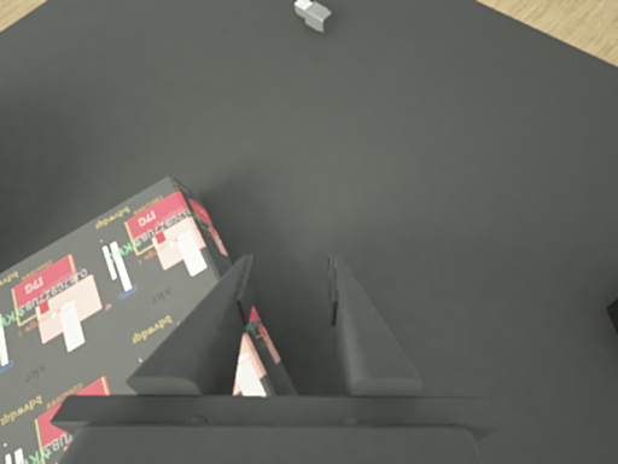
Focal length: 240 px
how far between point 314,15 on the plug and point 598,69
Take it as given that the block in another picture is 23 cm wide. That's roughly 18.1 cm.
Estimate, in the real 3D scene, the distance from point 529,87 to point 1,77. It's about 40.2 cm.
